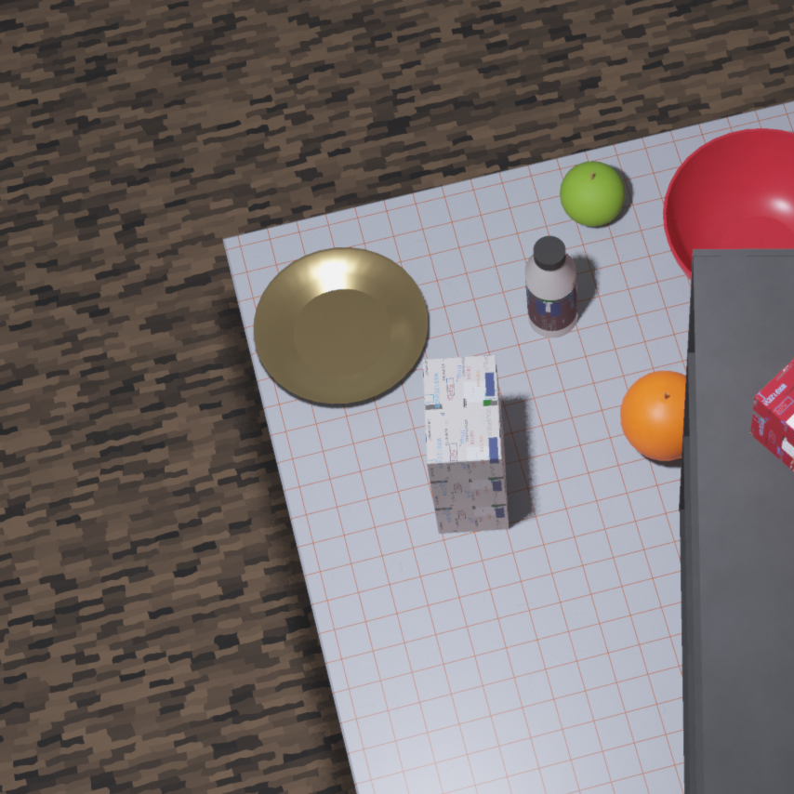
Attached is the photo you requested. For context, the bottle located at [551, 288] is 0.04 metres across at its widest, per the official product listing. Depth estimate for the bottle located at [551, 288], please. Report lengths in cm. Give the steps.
Real size = 4.0 cm (your figure)
Edge pixels: (526, 287), (576, 285)
Apparent size = sqrt((576 - 526)^2 + (287 - 285)^2) = 50 px
Focal length: about 2610 px
Depth = focal length * real size / apparent size = 2610 * 4.0 / 50 = 208.8 cm
